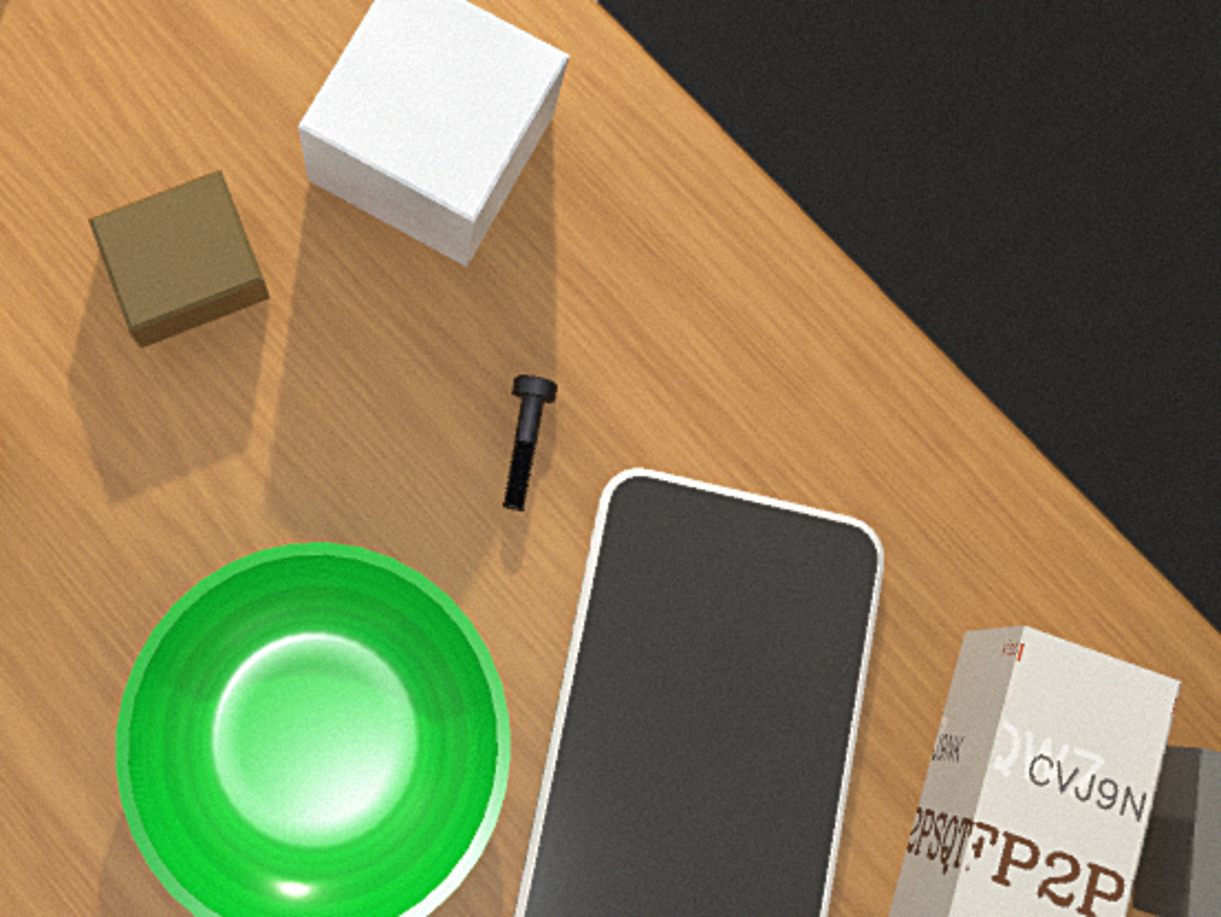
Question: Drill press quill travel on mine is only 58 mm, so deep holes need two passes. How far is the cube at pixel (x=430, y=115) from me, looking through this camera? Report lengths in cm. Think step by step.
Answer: True span ≈ 5.2 cm
Edge pixels: (339, 62), (524, 165)
Span in the image = √((524 - 339)² + (165 - 62)²) = 212 px
Focal length ≈ 1770 px
Depth = focal length × true span / span in the image = 1770 × 5.2 / 212 = 43.4 cm
